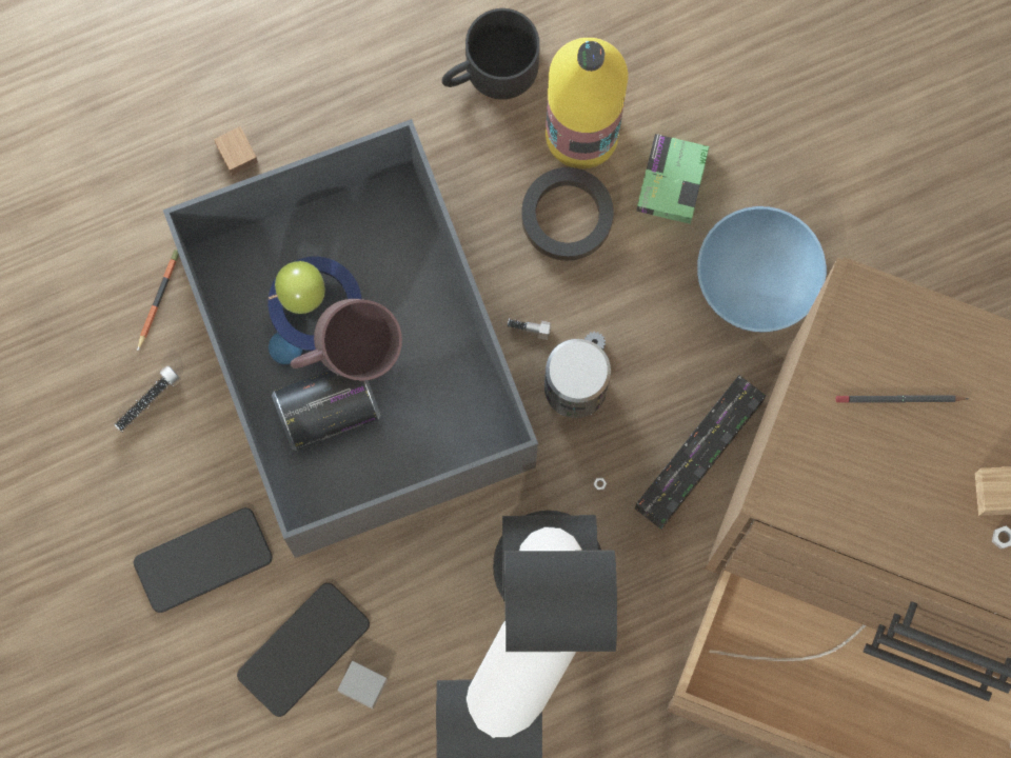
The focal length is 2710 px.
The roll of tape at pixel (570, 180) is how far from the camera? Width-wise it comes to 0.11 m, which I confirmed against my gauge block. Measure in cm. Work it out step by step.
Real size ≈ 11.0 cm (your figure)
Edge pixels: (521, 214), (612, 214)
Size in the image = 612 - 521 = 91 px
Distance from the camera = focal length · real size / size in the image = 2710 · 11.0 / 91 = 327.6 cm
